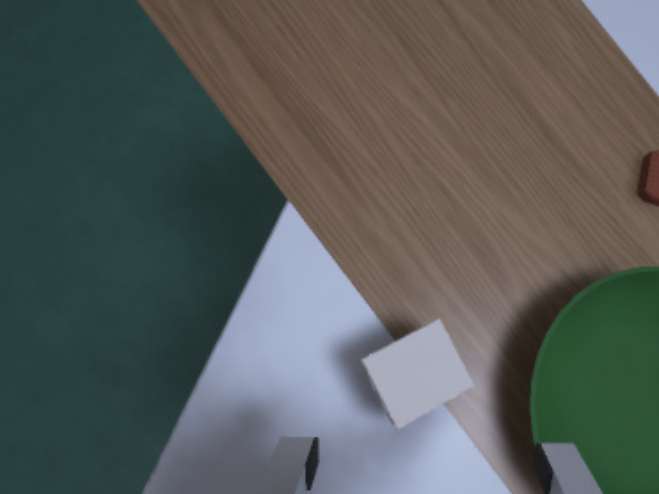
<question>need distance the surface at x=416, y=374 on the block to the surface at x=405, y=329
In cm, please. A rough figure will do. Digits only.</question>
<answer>6</answer>
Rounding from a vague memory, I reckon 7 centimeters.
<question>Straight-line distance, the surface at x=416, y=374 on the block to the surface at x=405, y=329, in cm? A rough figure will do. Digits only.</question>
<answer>6</answer>
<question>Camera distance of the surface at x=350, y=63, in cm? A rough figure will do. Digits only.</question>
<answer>30</answer>
